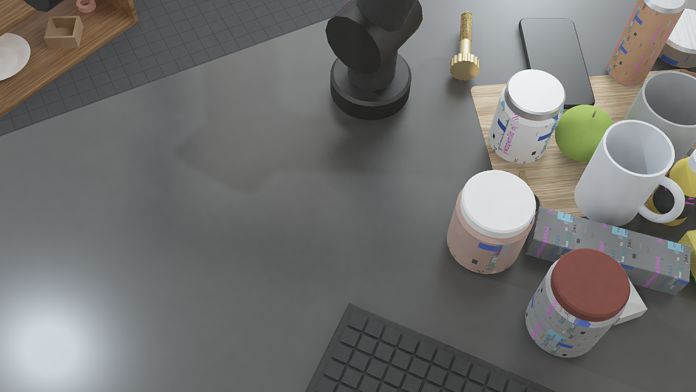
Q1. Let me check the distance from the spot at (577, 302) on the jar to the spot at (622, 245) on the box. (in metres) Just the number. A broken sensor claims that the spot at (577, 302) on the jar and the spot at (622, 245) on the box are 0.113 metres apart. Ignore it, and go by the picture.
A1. 0.151

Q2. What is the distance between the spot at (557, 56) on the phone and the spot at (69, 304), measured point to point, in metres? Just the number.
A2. 0.685

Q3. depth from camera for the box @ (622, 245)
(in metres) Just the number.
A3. 0.758

